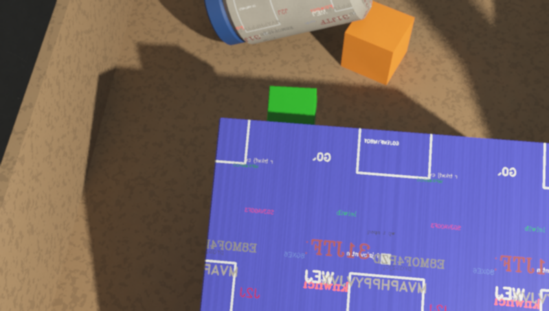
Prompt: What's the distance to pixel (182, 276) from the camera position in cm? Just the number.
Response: 49.3

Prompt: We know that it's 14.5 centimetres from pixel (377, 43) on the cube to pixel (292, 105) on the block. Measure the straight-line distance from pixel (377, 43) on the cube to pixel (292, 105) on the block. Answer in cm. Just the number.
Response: 14.5

